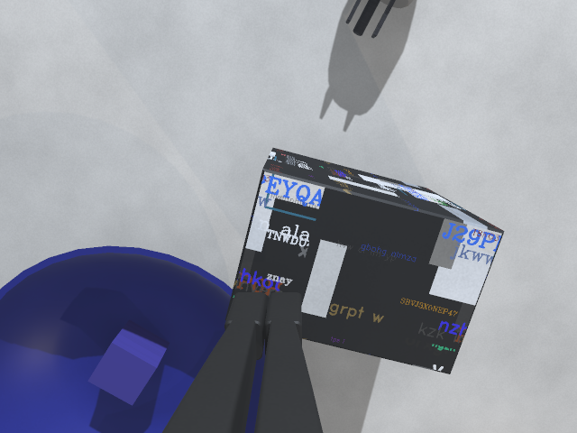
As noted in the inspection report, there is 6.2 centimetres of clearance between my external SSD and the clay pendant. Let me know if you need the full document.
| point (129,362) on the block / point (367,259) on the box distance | 13.7 centimetres |
